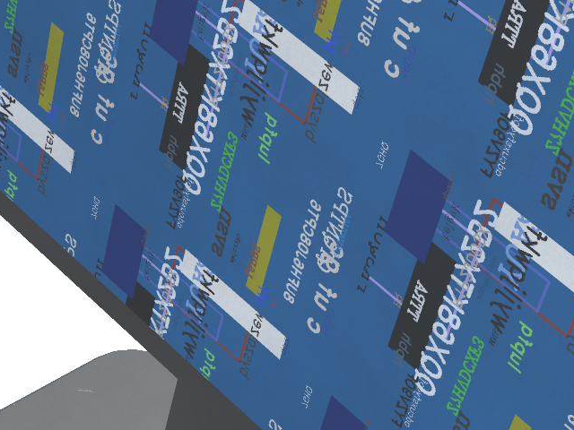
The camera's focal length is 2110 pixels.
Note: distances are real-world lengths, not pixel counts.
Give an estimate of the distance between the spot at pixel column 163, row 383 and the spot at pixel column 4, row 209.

5.4 in.

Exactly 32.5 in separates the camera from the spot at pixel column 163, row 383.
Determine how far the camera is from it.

32.5 in.

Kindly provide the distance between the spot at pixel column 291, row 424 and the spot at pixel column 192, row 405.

2.4 in.

